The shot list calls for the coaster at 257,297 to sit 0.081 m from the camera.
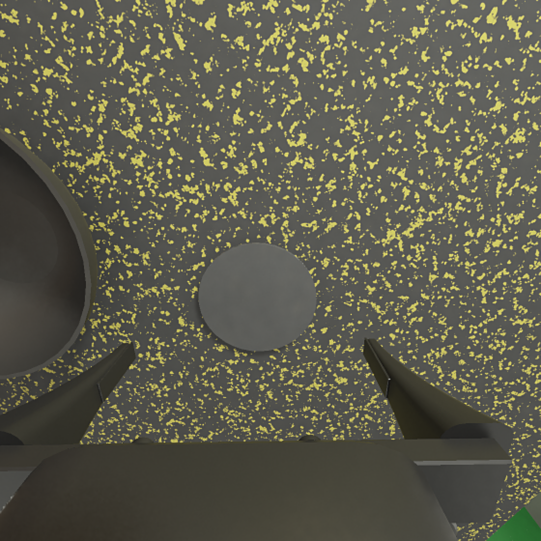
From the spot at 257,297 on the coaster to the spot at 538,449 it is 0.314 m.
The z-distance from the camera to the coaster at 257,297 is 0.218 m.
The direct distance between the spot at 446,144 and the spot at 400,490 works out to 0.205 m.
